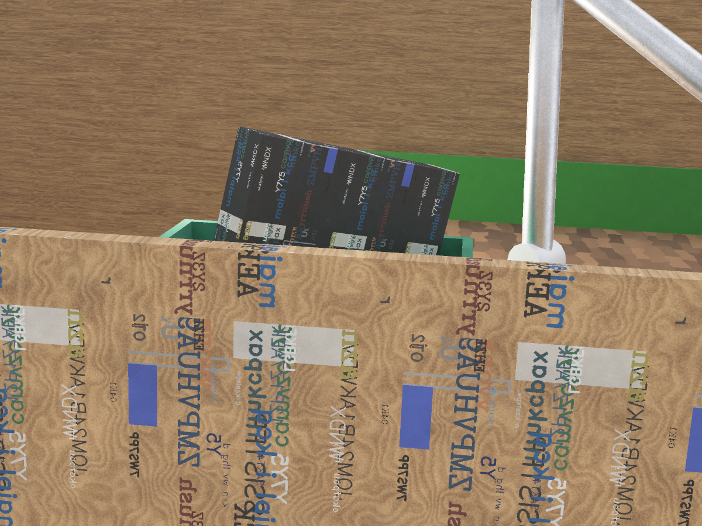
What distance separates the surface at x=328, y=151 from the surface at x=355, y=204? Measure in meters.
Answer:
0.08
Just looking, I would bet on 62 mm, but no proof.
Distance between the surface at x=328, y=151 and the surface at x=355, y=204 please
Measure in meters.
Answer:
0.08
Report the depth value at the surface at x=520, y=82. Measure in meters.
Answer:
4.1
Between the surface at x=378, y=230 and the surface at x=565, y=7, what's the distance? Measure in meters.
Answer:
3.066
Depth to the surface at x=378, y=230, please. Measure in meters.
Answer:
1.226
